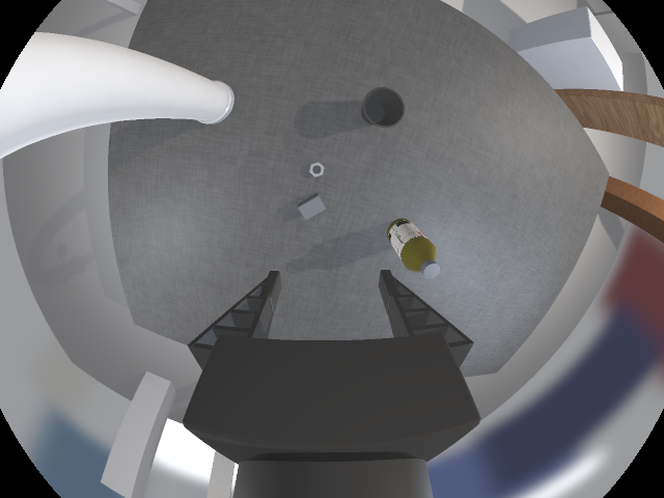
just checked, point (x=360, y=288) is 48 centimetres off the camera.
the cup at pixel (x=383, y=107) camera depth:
31.9 centimetres
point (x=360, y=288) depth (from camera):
48 centimetres
